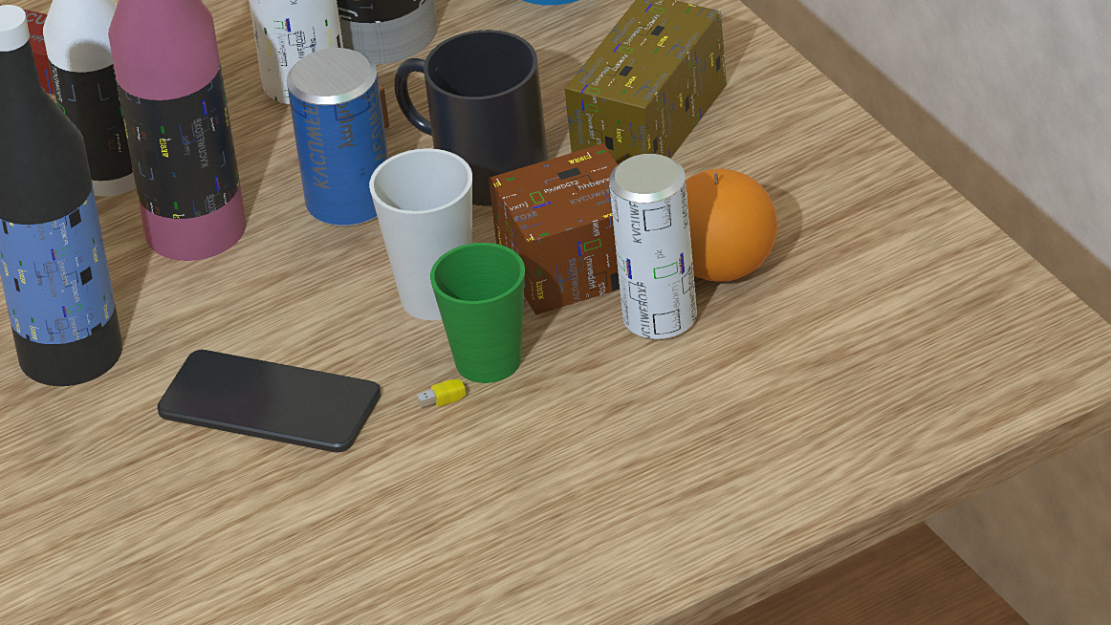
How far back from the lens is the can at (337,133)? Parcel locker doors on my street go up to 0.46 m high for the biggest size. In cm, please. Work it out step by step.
Actual size ≈ 13.3 cm
Endpoints: (327, 49), (352, 225)
Apparent size = √((352 − 327)² + (225 − 49)²) = 178 px
Focal length ≈ 4670 px
Distance from the camera = focal length × actual size ÷ apparent size = 4670 × 13.3 ÷ 178 = 348.9 cm
